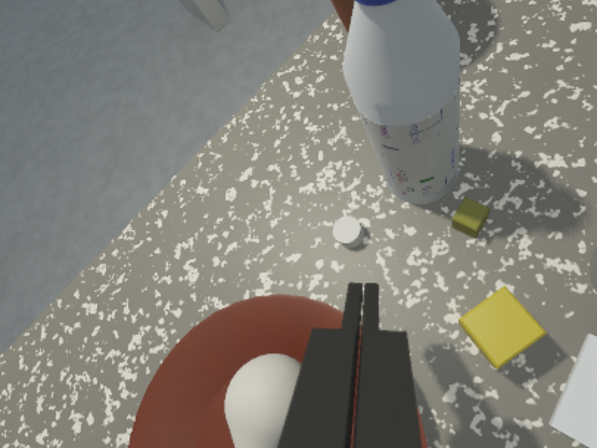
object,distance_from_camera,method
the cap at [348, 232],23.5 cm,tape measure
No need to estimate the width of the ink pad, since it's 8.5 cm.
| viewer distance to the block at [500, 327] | 15.7 cm |
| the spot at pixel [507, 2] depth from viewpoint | 25.9 cm |
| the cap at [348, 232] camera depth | 23.5 cm |
